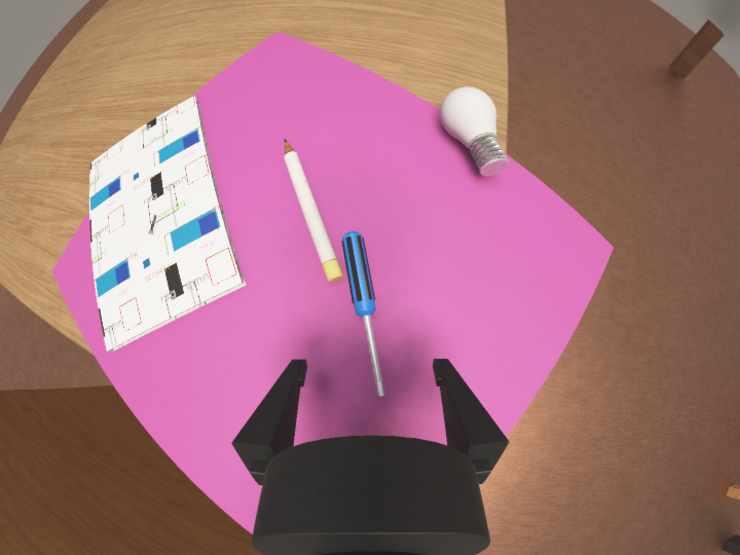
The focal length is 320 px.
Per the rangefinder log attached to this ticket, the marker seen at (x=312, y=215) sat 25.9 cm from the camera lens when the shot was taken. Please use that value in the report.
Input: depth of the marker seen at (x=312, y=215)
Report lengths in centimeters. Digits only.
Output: 25.9
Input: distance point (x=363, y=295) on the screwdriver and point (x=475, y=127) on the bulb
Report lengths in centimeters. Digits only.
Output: 17.2
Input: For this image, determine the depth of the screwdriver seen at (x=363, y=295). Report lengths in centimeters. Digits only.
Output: 24.1
